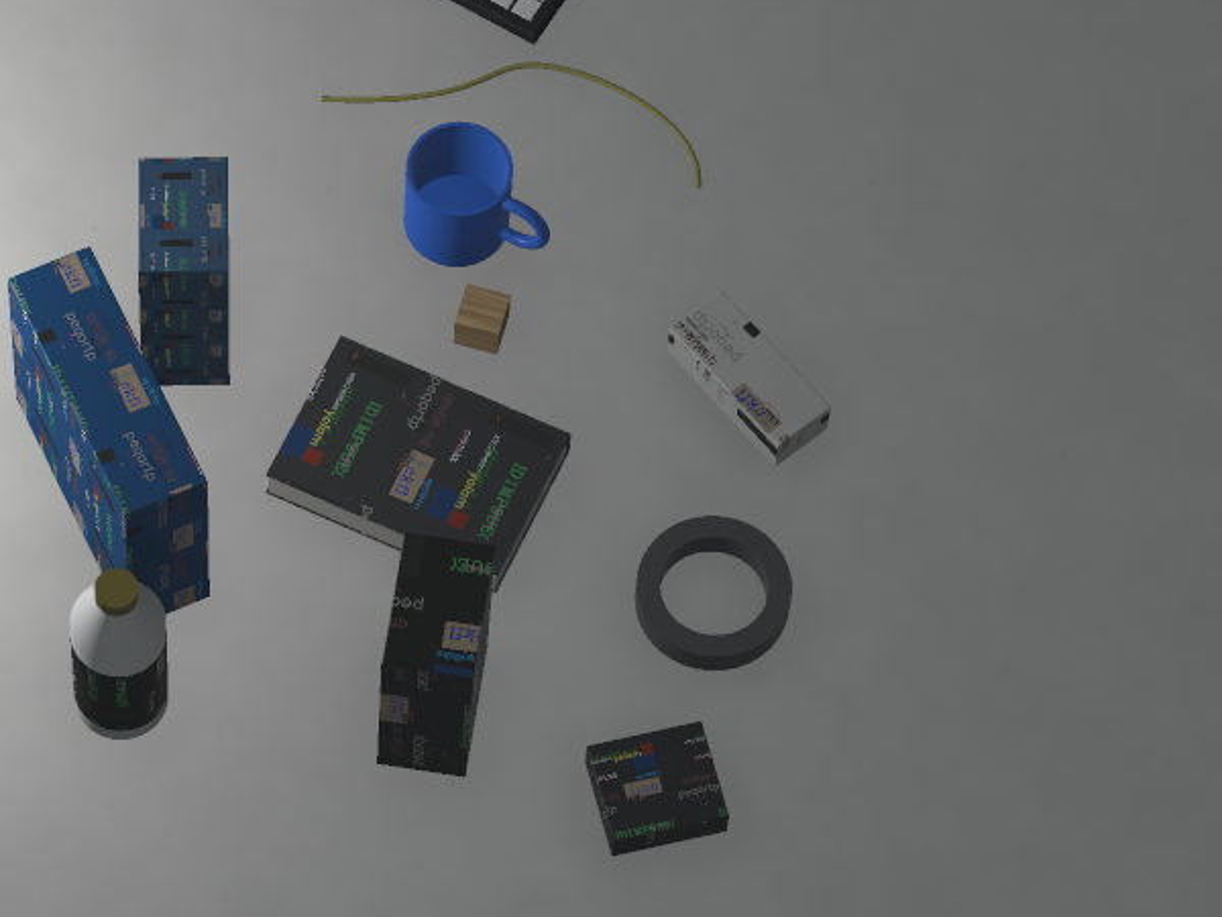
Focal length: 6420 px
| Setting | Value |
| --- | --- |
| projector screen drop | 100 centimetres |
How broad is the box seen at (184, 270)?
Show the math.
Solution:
Depth: about 443.0 cm
Edge pixels: (139, 271), (227, 271)
Size in pixels = 227 - 139 = 88 px
Physical size = depth * size in pixels / focal length = 443.0 * 88 / 6420 = 6.1 cm
